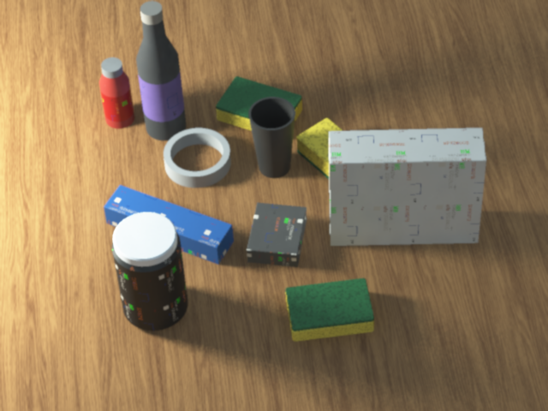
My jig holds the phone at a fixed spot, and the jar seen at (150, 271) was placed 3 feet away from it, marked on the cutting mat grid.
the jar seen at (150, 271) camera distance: 3 feet
